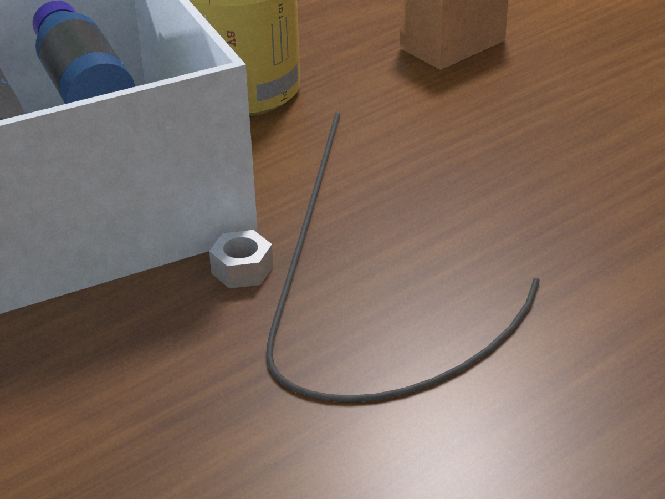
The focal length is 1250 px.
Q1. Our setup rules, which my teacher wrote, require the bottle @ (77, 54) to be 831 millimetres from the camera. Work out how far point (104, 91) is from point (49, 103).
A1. approx. 148 millimetres

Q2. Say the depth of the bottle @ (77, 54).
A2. approx. 742 millimetres

